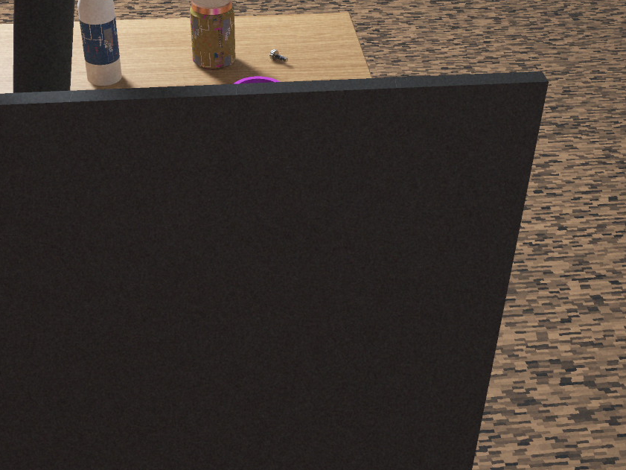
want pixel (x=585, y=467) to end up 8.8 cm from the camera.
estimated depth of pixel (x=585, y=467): 212.6 cm
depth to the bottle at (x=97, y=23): 159.7 cm
